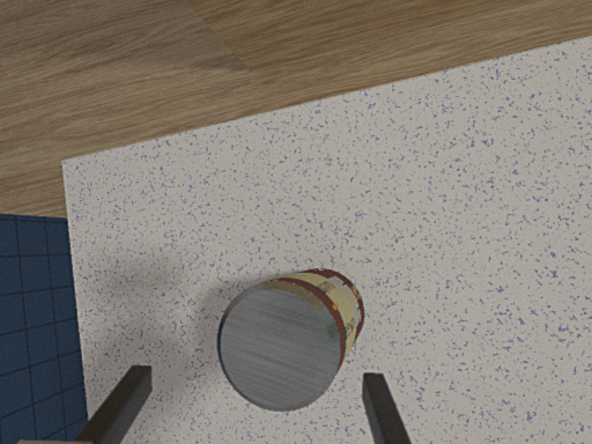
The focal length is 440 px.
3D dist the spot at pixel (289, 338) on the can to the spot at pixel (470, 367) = 0.161 m.
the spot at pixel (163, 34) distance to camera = 1.147 m.
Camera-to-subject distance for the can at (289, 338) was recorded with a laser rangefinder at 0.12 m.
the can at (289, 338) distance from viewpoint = 0.12 m.
